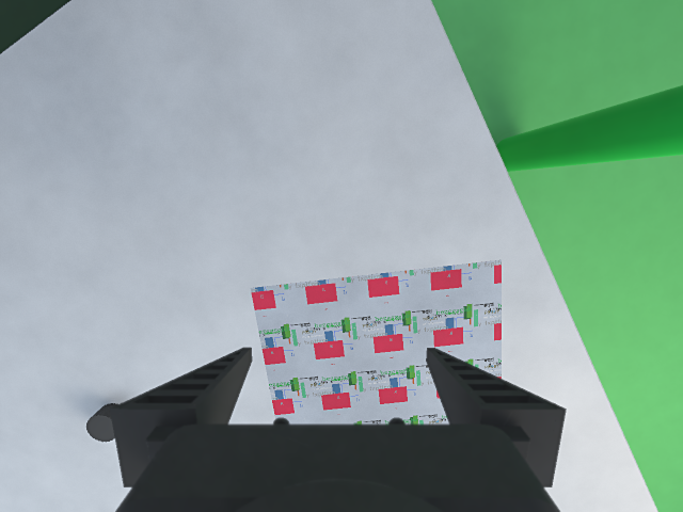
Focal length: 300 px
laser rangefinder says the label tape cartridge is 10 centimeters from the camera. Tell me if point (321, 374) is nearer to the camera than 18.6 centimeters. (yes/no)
no

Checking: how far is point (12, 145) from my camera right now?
Maybe 22.6 centimeters.

